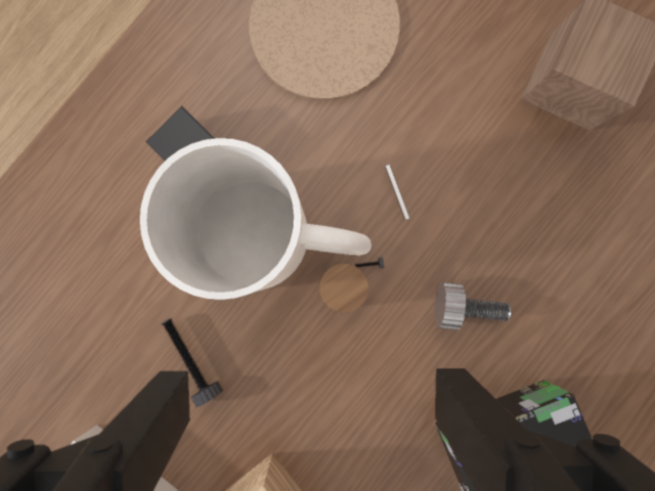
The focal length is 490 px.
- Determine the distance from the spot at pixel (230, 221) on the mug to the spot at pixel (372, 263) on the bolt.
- 9.6 cm.
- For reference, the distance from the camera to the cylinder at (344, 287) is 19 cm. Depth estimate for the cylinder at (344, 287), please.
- 19 cm.
